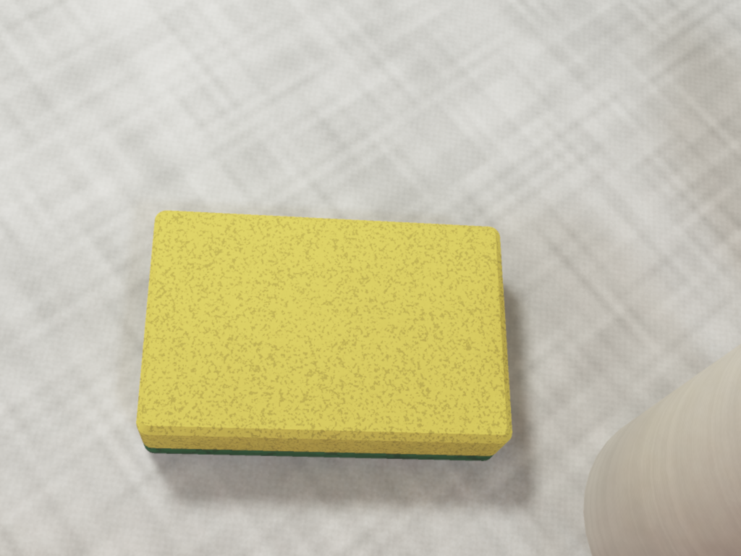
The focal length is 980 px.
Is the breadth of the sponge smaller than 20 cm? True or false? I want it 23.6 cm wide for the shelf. true
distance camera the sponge about 27.7 cm
